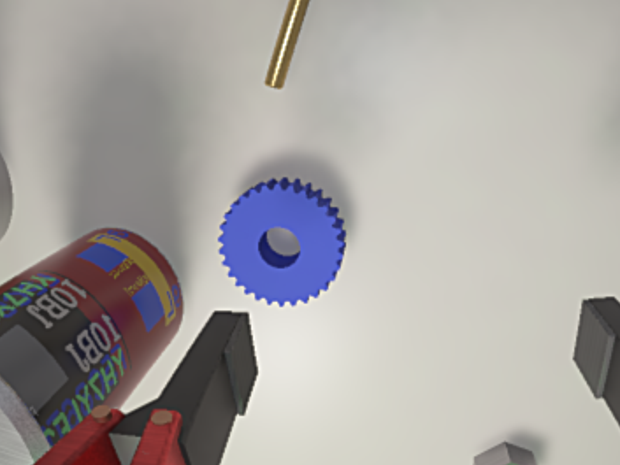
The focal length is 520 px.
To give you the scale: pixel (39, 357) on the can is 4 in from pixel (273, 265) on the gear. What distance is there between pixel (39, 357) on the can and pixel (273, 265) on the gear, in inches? 4 in.
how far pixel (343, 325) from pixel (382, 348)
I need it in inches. 0.8 in.
